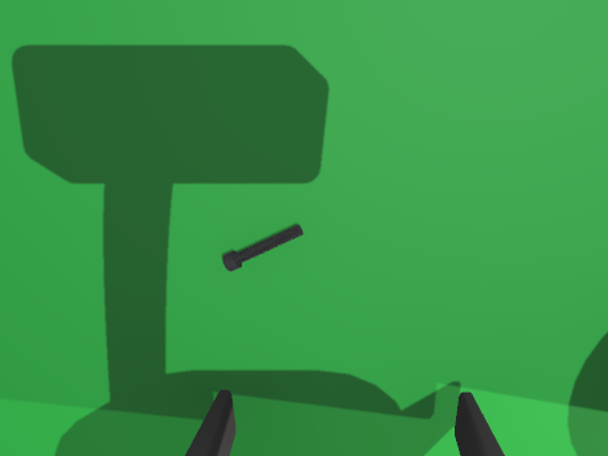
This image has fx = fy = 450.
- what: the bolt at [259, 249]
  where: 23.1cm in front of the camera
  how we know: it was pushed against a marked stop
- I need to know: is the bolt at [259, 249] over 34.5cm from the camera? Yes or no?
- No
